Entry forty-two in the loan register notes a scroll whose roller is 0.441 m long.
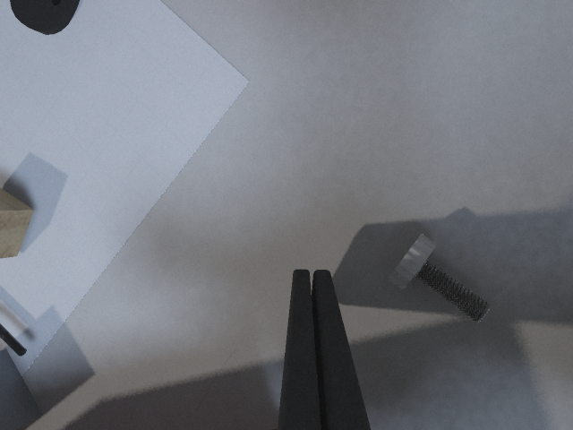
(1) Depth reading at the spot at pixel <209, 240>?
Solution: Approx. 0.147 m.
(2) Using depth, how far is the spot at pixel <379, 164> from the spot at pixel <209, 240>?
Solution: Approx. 0.057 m.
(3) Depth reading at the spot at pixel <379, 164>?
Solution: Approx. 0.129 m.
